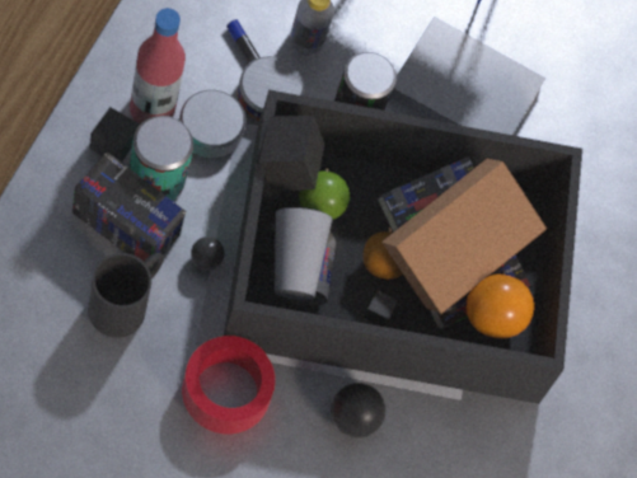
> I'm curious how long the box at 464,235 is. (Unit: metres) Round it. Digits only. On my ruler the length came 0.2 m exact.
0.2
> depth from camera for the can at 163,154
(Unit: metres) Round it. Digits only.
3
